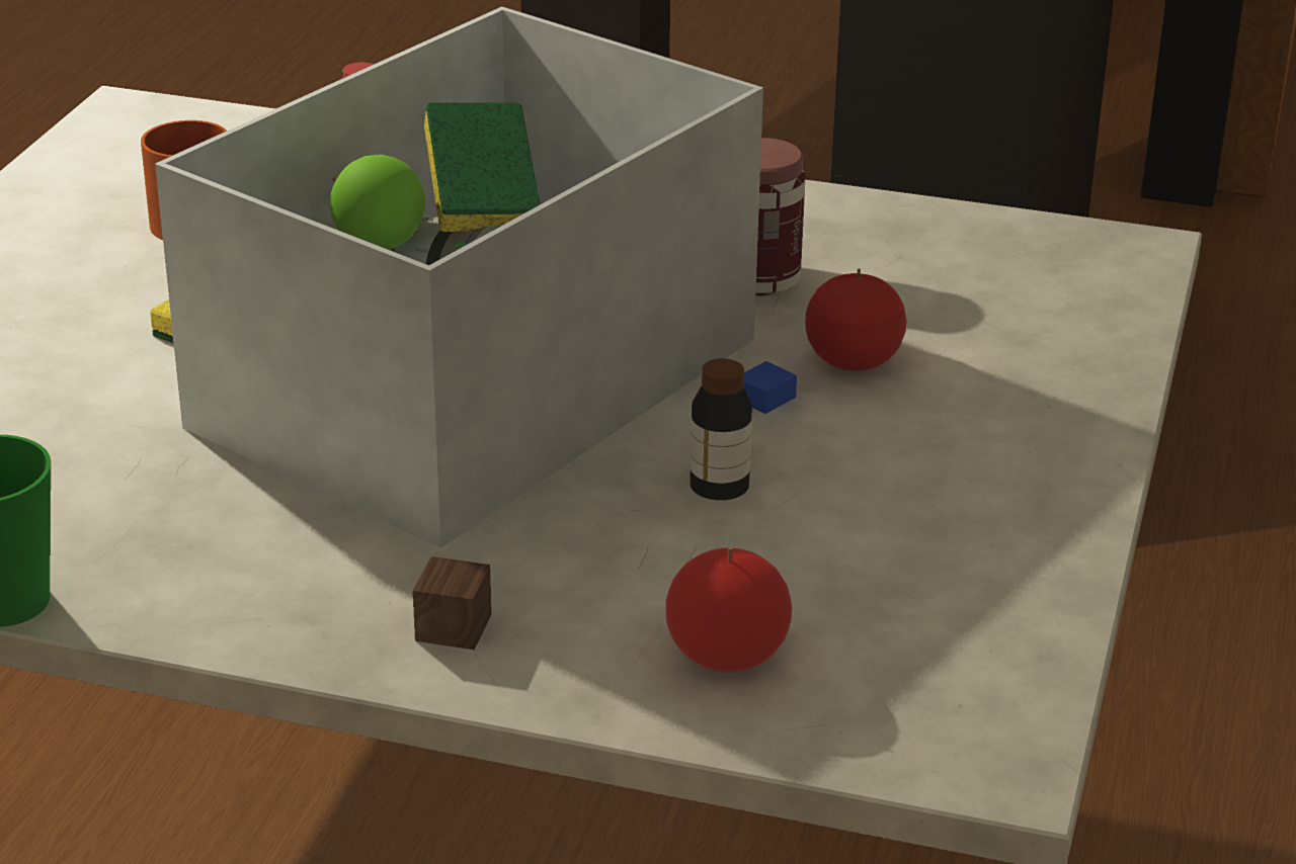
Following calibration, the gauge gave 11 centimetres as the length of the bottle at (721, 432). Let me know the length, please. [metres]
0.11 meters
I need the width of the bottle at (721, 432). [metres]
about 0.04 meters
